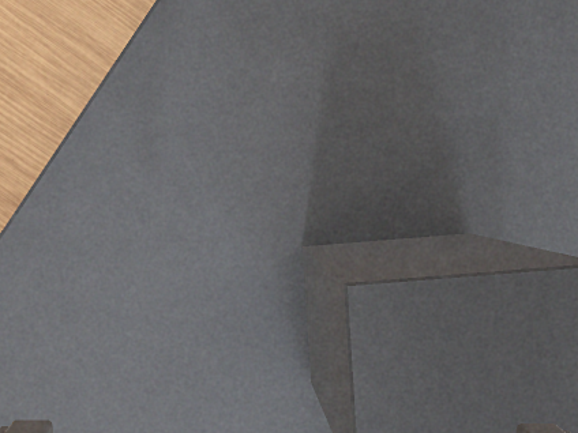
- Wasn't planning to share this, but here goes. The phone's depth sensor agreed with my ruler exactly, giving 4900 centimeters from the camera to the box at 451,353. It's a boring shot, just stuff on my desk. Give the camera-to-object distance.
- 4900 centimeters can't be right. It looks like about 17.8 centimeters.
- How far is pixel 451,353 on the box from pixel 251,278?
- Approximately 10.8 centimeters.
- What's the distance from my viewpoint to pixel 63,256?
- Approximately 25.7 centimeters.
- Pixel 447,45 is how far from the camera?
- Approximately 26.9 centimeters.
